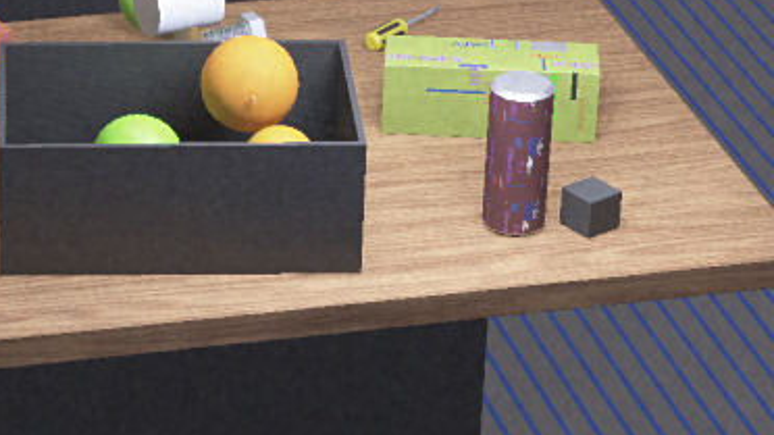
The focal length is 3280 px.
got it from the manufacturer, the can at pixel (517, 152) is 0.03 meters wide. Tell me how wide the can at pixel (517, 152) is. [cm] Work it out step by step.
Actual size = 3.0 cm (your figure)
So the width is 3.0 cm.
